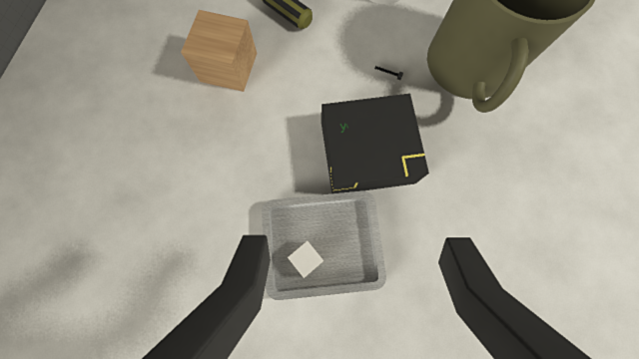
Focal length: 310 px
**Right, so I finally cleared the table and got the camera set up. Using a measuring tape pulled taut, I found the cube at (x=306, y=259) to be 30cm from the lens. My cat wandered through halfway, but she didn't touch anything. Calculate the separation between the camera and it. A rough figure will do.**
30cm

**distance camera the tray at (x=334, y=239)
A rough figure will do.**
33cm

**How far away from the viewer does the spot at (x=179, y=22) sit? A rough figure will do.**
40cm

